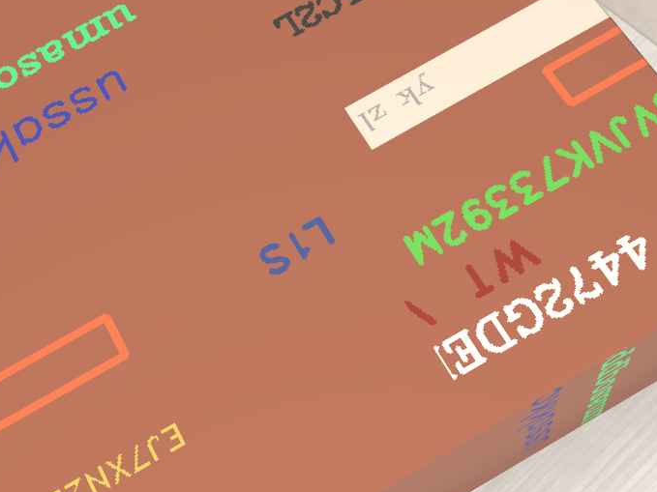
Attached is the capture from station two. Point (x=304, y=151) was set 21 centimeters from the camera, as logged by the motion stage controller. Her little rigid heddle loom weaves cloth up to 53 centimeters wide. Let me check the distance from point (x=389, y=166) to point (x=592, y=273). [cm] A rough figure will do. 4
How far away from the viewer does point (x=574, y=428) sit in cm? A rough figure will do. 23
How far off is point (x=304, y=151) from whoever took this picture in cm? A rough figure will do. 21
